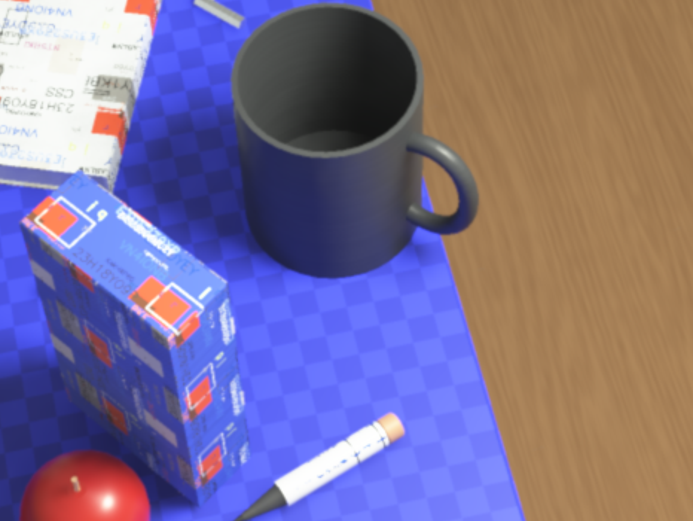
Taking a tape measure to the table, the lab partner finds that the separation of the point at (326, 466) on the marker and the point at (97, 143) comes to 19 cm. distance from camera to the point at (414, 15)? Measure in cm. 185.4
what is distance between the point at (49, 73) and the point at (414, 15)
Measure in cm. 91.2
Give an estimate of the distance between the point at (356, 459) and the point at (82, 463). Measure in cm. 11.5
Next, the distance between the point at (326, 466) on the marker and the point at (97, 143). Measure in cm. 19
